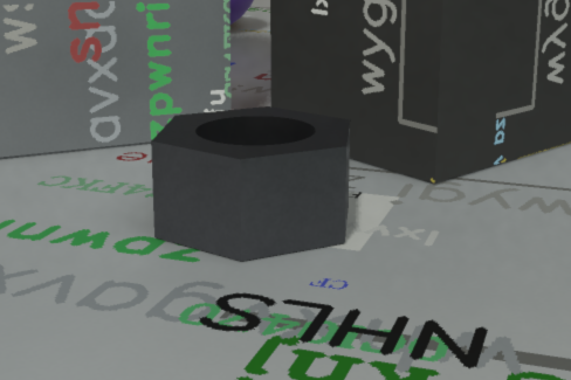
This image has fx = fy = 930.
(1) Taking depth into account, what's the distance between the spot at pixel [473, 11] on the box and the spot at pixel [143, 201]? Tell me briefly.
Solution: About 8.9cm, straight-line.
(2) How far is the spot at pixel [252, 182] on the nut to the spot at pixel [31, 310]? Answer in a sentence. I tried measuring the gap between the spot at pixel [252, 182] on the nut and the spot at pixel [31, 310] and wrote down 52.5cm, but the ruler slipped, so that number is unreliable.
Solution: It's about 4.5cm.
